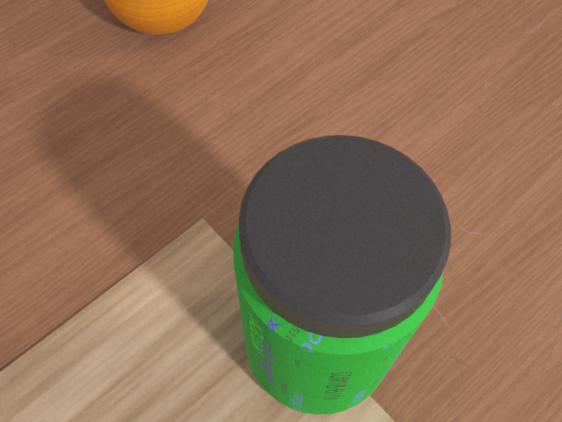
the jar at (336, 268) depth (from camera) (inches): 6.3
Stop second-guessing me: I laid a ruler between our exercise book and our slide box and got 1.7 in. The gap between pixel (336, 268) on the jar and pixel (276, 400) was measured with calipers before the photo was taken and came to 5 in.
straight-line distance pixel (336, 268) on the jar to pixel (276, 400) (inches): 5
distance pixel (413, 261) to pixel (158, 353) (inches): 6.1
